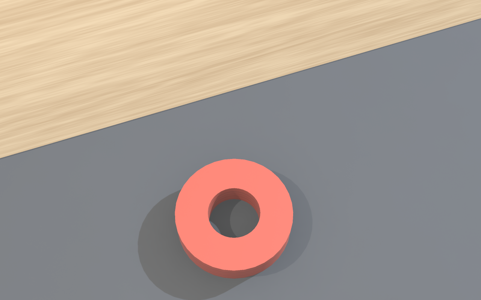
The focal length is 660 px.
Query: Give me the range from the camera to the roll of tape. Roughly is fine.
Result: 41 cm or so.
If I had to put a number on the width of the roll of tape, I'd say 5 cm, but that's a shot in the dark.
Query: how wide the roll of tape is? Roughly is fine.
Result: Approximately 7 cm.
